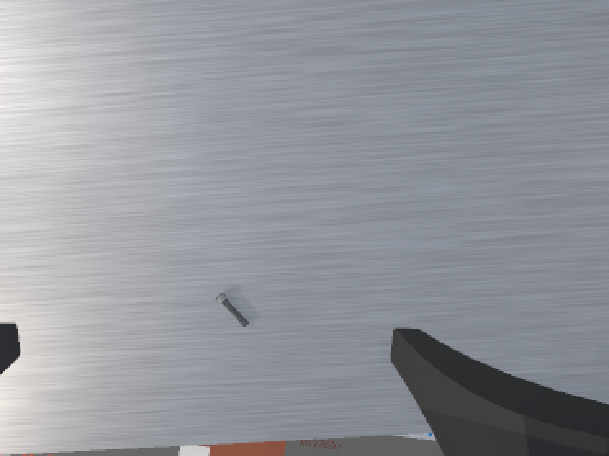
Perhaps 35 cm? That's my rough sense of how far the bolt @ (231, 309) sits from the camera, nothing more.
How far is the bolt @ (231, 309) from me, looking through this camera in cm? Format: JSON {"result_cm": 24.8}
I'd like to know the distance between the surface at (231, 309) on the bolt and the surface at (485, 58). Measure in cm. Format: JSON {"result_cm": 19}
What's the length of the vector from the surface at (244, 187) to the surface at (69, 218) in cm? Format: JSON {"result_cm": 10.1}
